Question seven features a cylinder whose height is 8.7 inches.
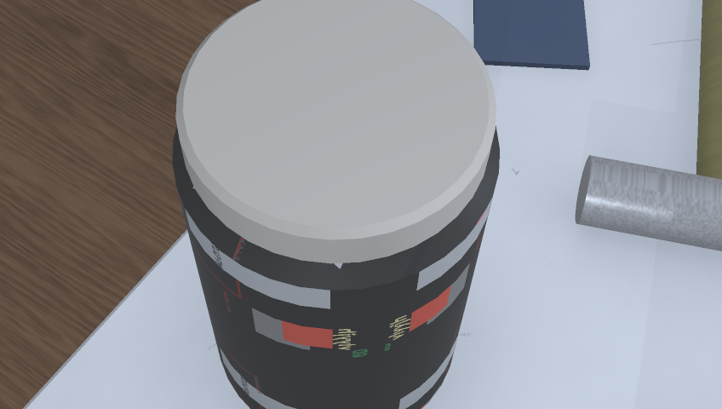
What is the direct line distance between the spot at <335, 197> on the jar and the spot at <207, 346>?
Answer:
5.8 inches
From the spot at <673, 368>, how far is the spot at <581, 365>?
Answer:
1.3 inches
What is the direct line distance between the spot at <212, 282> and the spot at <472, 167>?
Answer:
3.1 inches
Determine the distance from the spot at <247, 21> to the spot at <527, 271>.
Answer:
6.6 inches
